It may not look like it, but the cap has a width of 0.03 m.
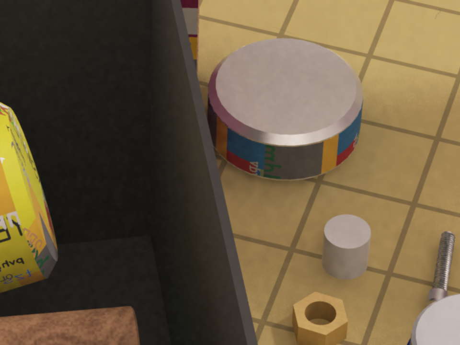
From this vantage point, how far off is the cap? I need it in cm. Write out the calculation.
True size = 3.0 cm (your figure)
Endpoints: (322, 245), (369, 248)
Apparent size = sqrt((369 - 322)^2 + (248 - 245)^2) = 47 px
Focal length: about 2350 px
Distance from the camera = focal length * true size / apparent size = 2350 * 3.0 / 47 = 150.0 cm
